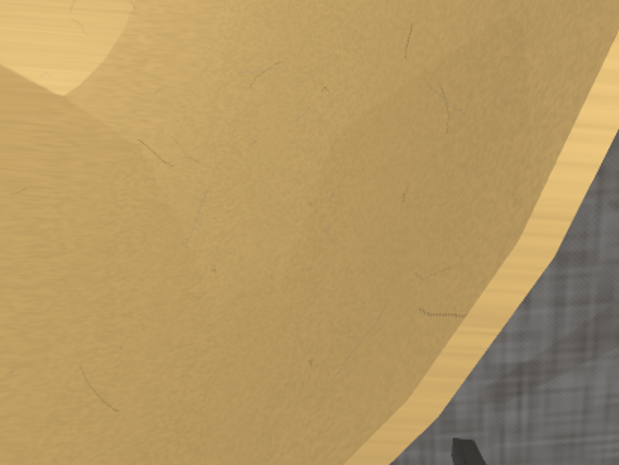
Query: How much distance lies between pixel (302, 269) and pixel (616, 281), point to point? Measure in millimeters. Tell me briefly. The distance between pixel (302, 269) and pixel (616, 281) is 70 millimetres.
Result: 70 millimeters
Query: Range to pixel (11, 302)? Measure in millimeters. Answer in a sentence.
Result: The camera is 94 millimeters from pixel (11, 302).
